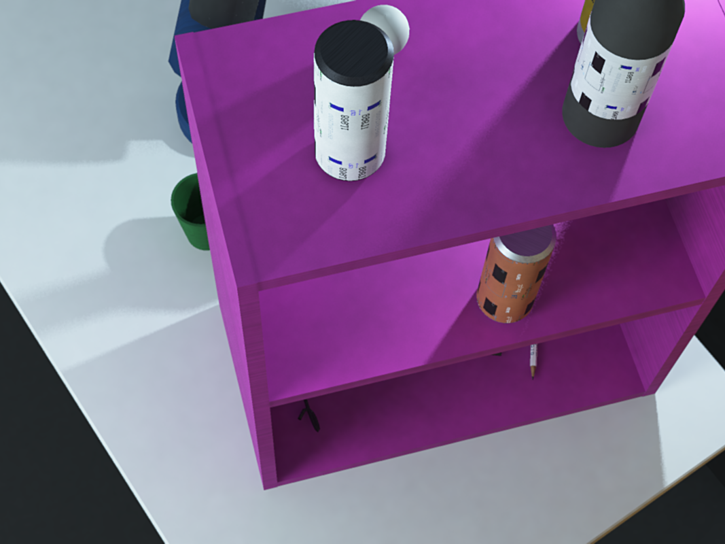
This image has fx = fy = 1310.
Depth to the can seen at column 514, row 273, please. 111 centimeters
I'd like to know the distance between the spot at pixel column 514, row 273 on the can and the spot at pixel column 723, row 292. 98 centimeters
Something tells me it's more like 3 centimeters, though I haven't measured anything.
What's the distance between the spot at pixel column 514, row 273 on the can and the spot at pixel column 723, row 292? 98 centimeters
